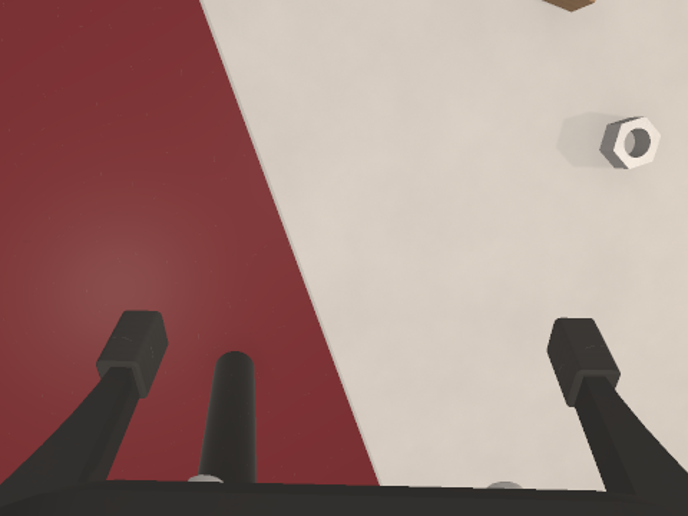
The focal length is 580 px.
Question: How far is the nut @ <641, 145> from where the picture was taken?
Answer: 40.9 centimetres

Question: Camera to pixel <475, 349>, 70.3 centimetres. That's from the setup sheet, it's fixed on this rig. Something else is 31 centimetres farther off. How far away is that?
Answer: 101.3 centimetres

